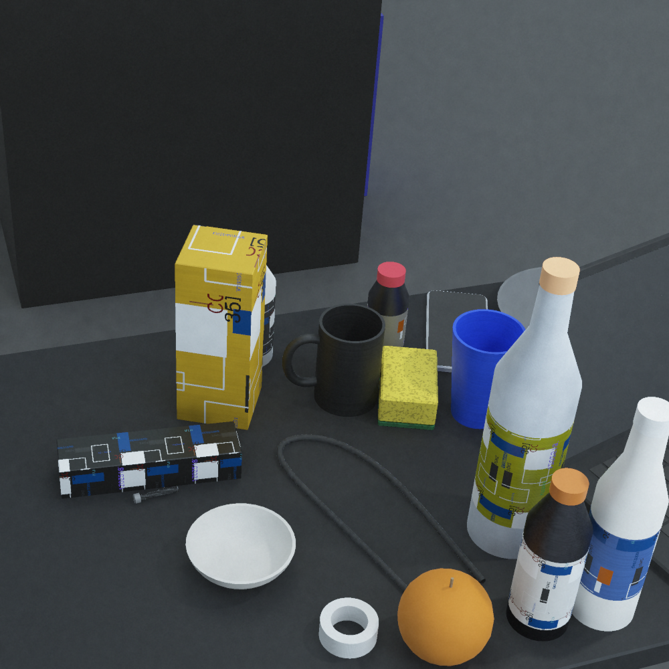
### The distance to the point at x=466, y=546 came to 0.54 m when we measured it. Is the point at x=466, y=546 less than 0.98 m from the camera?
yep

